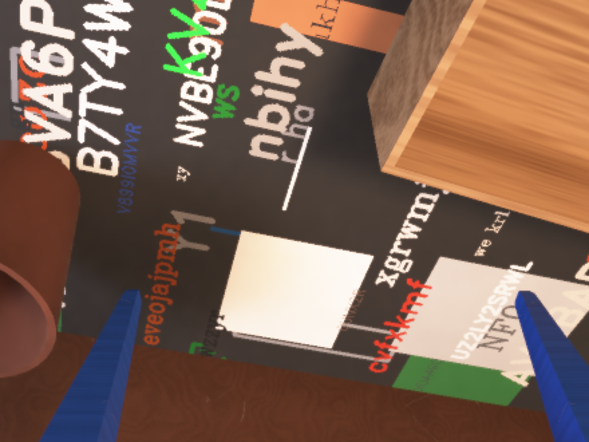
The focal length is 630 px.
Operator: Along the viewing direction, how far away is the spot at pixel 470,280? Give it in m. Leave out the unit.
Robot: 0.341
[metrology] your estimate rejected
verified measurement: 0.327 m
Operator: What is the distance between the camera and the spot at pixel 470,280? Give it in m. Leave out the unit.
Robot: 0.327
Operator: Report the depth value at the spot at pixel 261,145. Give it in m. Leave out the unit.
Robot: 0.274
